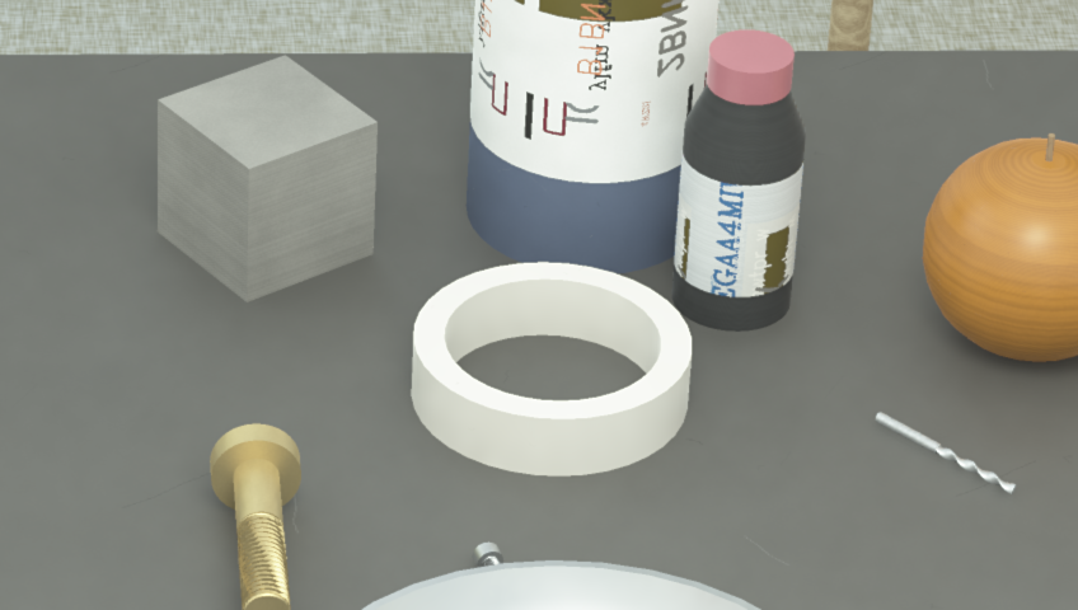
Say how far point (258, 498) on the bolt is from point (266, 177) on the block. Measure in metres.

0.16 m

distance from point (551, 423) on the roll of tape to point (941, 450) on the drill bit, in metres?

0.14 m

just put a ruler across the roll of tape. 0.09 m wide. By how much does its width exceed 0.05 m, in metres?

0.04 m

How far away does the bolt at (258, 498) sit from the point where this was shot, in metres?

1.49 m

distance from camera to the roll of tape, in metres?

1.54 m

